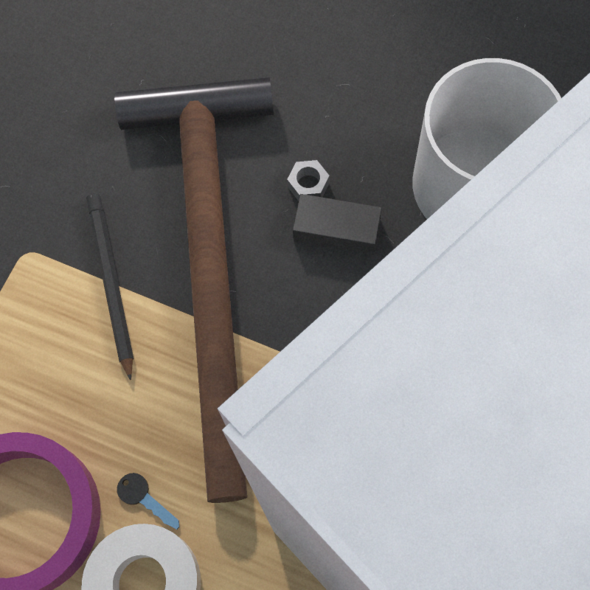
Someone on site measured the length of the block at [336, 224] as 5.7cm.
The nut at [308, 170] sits 69.1cm from the camera.
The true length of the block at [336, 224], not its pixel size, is 5.7cm.
